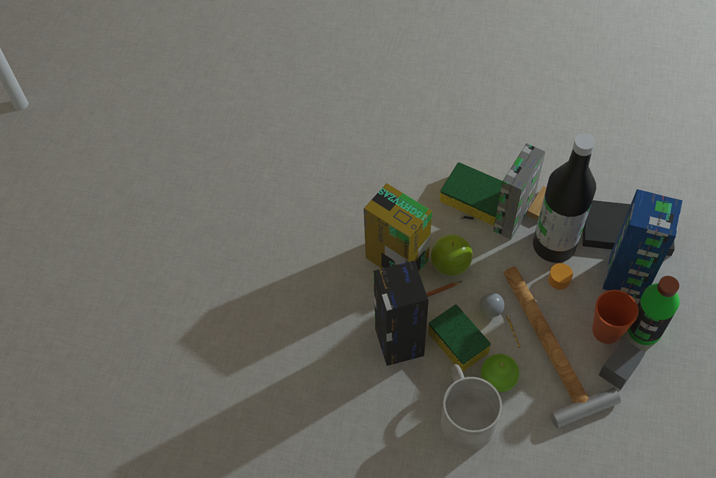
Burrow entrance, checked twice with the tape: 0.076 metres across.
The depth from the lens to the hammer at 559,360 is 1.52 metres.
